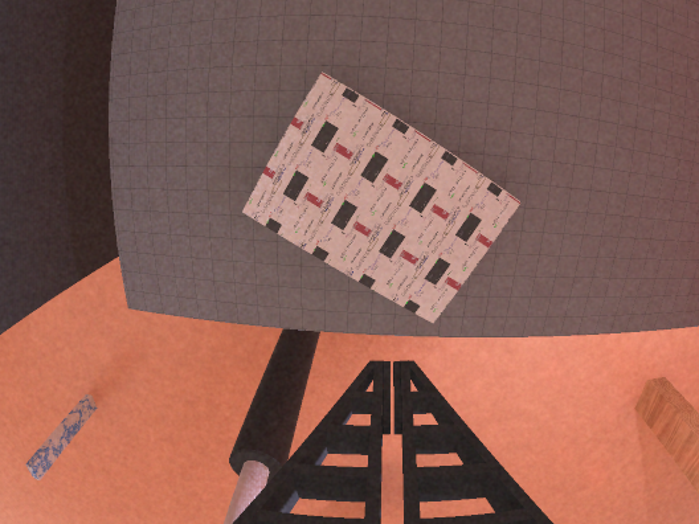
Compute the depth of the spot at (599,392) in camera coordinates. About 125.9 cm from the camera.
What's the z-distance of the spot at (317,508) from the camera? Maybe 157.5 cm.
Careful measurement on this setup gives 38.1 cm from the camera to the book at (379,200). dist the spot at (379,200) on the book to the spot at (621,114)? Straight line: 30.4 cm.
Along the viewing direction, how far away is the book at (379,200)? 38.1 cm, as you mentioned.
